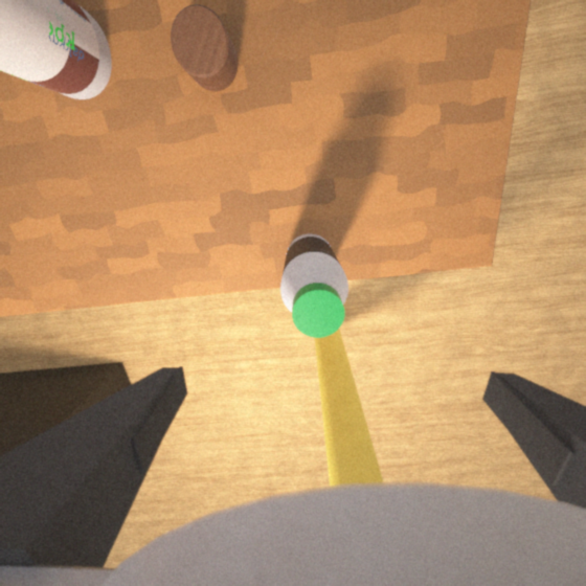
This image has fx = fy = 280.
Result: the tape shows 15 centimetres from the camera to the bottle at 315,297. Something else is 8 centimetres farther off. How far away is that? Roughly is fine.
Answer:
23 centimetres
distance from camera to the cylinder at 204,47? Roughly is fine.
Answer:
Around 19 centimetres
